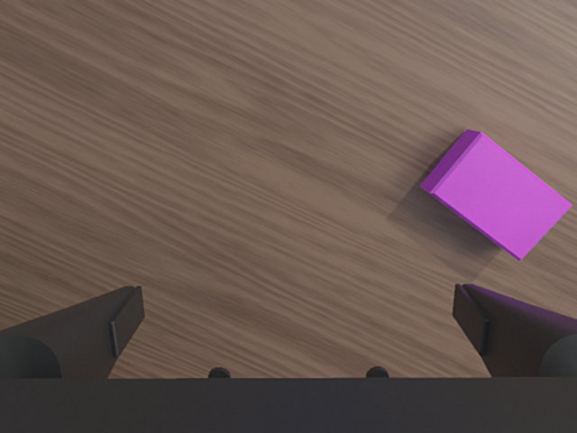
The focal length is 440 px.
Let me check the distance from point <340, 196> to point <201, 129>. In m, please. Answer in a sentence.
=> The Euclidean distance from point <340, 196> to point <201, 129> measures 0.075 meters.
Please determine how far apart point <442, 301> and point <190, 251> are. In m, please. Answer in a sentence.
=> A straight line from point <442, 301> to point <190, 251> would be 0.136 meters long.
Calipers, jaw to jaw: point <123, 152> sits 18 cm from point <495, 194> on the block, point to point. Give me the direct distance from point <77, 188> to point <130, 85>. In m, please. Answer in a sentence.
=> As the crow flies, point <77, 188> to point <130, 85> is 0.06 meters.
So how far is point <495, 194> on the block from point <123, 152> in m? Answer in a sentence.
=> The straight-line distance between point <495, 194> on the block and point <123, 152> is 0.18 meters.
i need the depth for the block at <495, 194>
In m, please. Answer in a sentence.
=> Relative to the camera, the block at <495, 194> sits at a depth of 0.203 meters.
